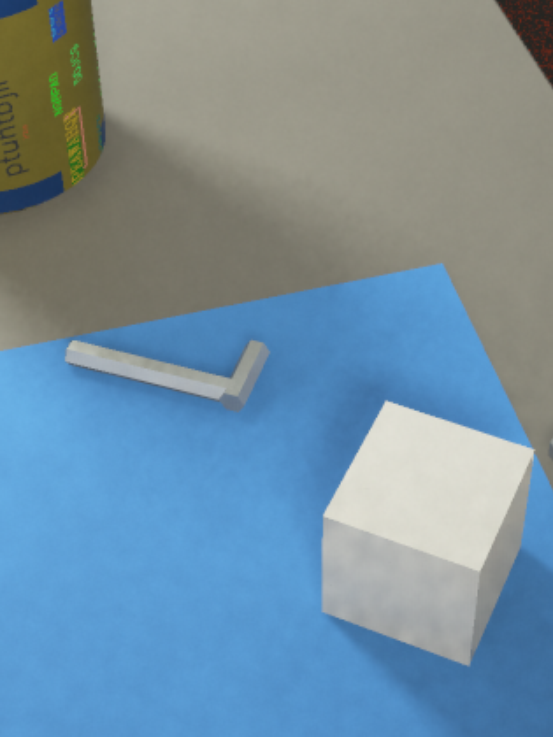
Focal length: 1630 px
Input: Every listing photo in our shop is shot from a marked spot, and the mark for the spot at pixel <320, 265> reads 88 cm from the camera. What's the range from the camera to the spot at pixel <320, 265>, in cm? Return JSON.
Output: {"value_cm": 88}
